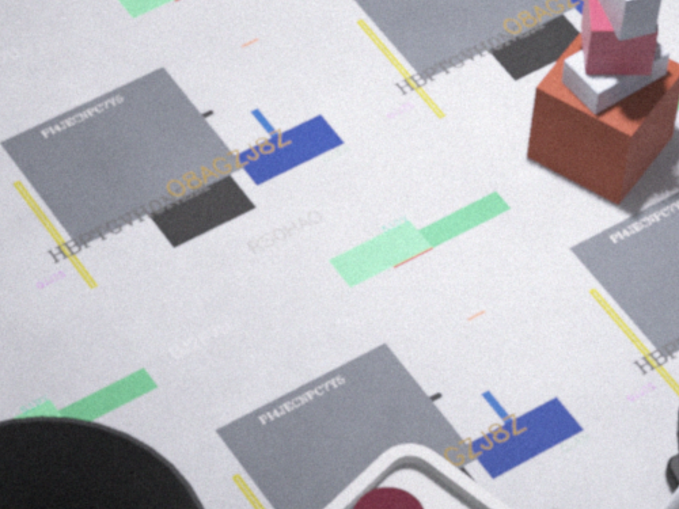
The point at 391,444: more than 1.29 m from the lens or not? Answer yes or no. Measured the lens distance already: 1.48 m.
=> Yes
